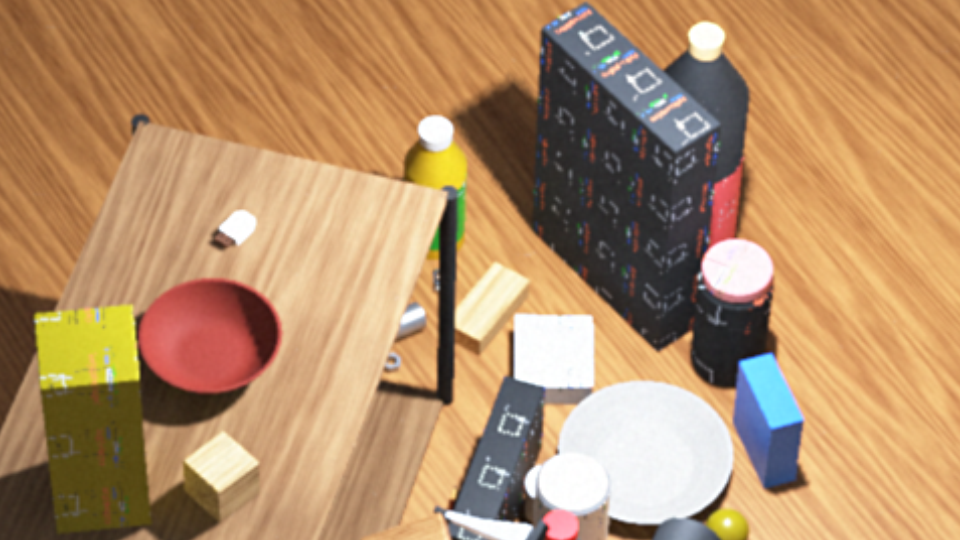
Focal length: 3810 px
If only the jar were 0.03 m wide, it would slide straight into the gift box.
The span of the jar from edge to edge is 0.07 m.
